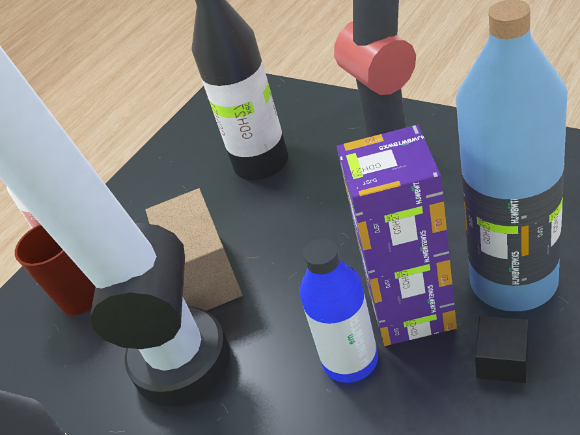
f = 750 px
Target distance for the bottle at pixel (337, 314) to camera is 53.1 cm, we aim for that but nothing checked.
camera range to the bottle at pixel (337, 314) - 65.9 cm.
